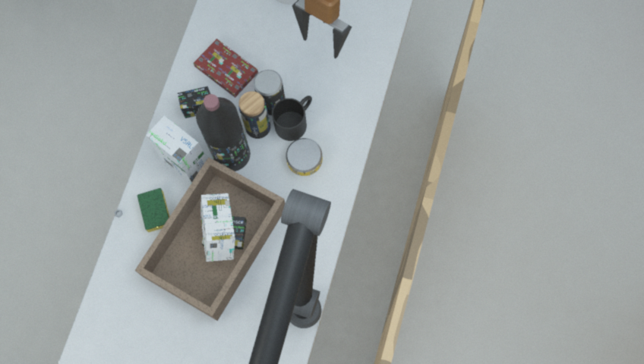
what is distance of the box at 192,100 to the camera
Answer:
1.86 m.
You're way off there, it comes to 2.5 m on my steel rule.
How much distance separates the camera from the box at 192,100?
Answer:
2.5 m.
